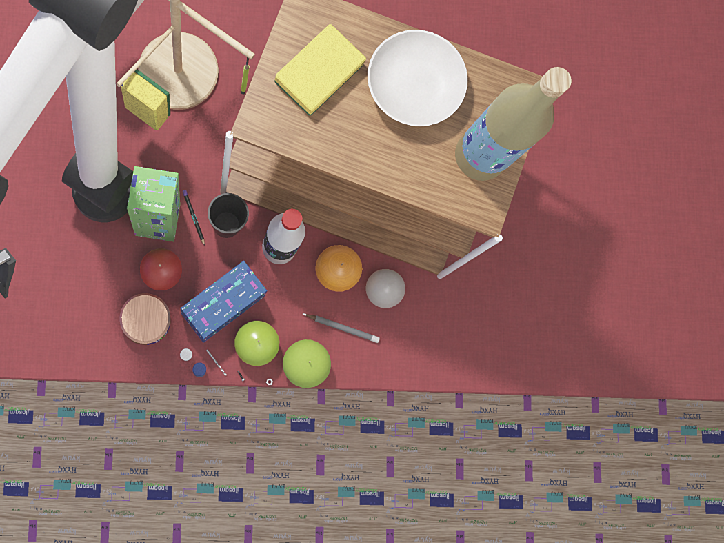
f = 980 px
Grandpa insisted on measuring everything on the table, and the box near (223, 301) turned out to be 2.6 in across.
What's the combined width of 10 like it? 26 in
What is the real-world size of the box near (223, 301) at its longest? roughly 5.2 in
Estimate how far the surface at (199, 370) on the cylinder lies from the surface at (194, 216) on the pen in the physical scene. roughly 10.5 in
